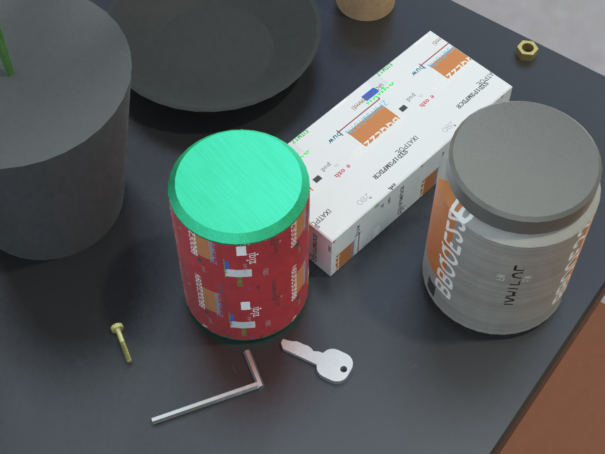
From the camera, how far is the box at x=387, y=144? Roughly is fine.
68 cm
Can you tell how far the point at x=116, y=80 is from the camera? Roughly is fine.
60 cm
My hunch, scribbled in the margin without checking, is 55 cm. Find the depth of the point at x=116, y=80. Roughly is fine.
60 cm
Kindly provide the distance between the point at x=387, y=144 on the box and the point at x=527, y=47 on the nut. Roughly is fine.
16 cm
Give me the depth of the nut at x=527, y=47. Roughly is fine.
78 cm
